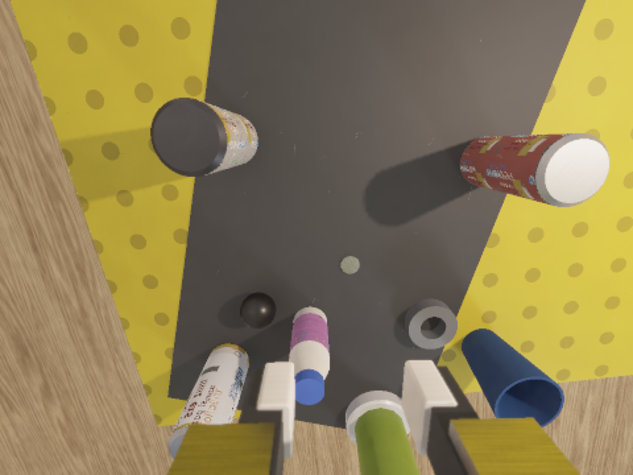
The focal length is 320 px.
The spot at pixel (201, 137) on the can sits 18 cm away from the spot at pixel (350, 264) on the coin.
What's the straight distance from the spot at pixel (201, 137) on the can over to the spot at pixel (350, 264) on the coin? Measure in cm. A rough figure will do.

18 cm

